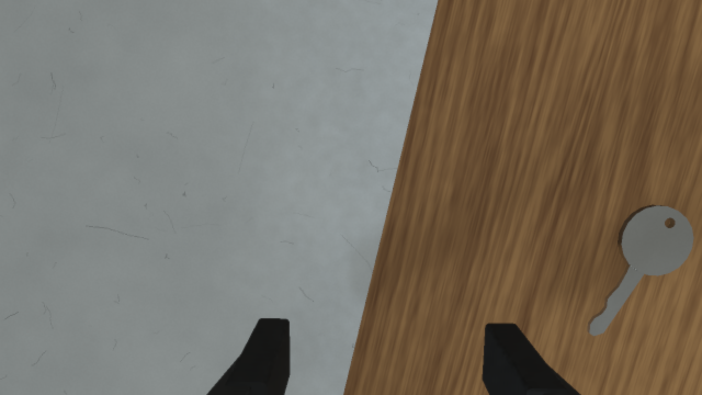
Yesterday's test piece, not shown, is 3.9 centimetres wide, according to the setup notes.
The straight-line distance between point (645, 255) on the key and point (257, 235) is 15.1 centimetres.
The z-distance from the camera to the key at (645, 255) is 18.8 centimetres.
